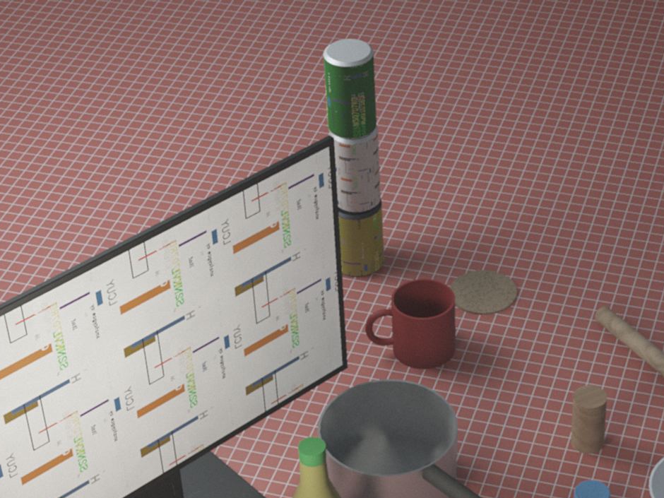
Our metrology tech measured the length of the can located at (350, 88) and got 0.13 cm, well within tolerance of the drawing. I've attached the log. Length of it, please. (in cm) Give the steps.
0.13 cm can't be right, so I'll go by the picture.
Depth ≈ 234.6 cm
Edge pixels: (347, 39), (353, 139)
Apparent span = sqrt((353 - 347)^2 + (139 - 39)^2) = 100 px
Focal length ≈ 1760 px
Physical span = depth * apparent span / focal length = 234.6 * 100 / 1760 = 13.3 cm
